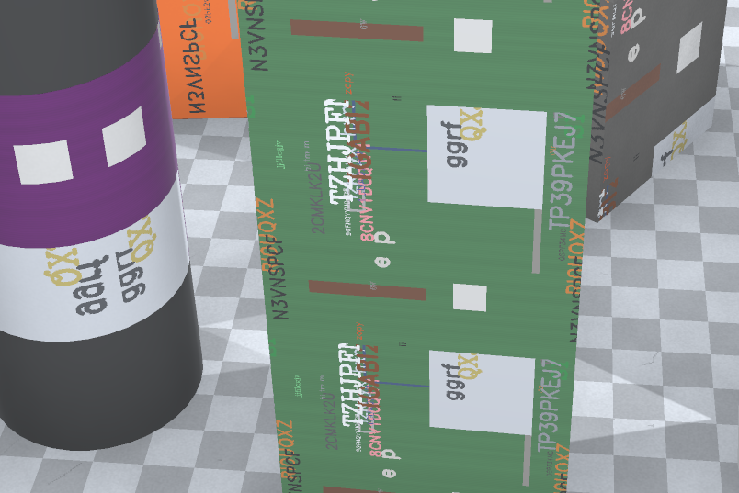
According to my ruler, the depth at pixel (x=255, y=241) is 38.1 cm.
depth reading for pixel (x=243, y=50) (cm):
23.5
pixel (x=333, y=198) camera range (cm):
25
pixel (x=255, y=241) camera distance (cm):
38.1
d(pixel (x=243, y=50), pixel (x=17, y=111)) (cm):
5.9
